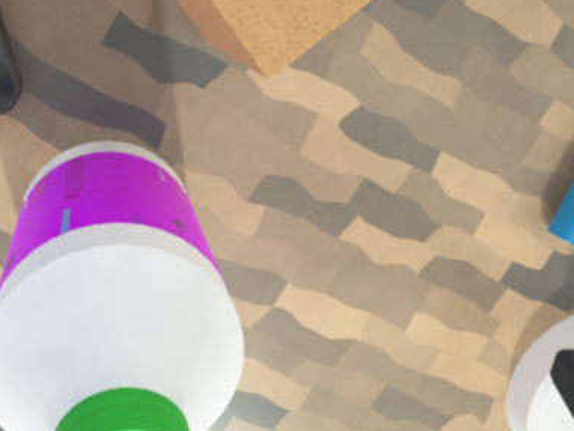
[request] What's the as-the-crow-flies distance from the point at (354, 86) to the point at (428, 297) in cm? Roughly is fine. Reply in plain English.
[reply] I get 11 cm.
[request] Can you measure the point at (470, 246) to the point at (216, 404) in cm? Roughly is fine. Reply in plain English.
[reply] Around 18 cm.
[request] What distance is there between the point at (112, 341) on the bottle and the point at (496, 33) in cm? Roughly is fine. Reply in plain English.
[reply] My estimate is 21 cm.
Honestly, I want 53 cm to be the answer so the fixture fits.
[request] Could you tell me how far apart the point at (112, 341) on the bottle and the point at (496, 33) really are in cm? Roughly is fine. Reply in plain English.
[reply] approx 21 cm
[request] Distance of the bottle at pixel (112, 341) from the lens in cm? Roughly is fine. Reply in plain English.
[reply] Close to 14 cm.
